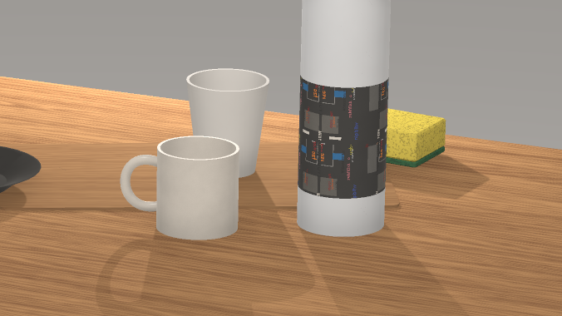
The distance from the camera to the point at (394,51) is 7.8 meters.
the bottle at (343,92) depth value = 4.3 meters
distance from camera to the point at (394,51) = 7.8 meters
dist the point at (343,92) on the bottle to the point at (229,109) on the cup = 0.2 meters
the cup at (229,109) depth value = 4.5 meters
